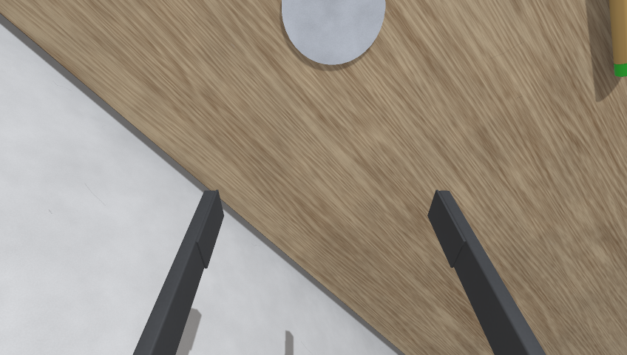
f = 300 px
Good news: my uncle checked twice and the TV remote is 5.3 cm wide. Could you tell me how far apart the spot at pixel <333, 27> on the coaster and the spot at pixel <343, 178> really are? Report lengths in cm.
16.8
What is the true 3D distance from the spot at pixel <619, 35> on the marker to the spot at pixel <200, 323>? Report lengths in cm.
47.8
